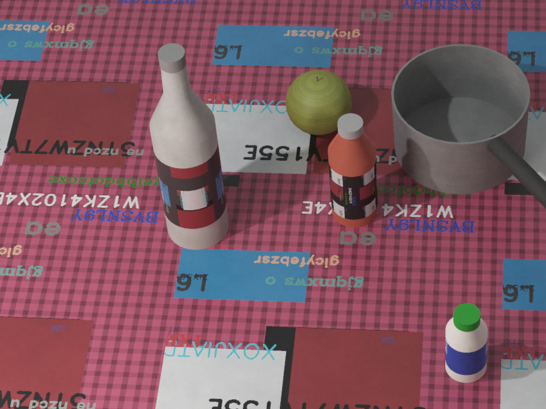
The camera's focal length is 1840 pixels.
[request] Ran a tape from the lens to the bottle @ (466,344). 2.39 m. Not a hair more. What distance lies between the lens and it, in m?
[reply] 2.39 m
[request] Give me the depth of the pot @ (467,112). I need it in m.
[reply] 2.76 m
